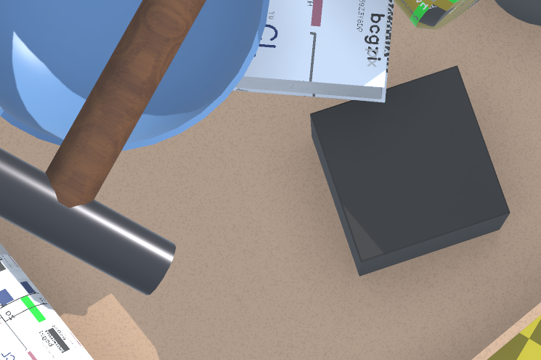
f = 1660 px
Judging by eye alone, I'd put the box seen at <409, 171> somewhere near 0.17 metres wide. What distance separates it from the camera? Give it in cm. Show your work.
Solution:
Real size ≈ 8.4 cm
Opposite edges: (332, 195), (485, 144)
Apparent size = √((485 − 332)² + (195 − 144)²) = 161 px
Distance from the camera = focal length × real size ÷ apparent size = 1660 × 8.4 ÷ 161 = 86.6 cm
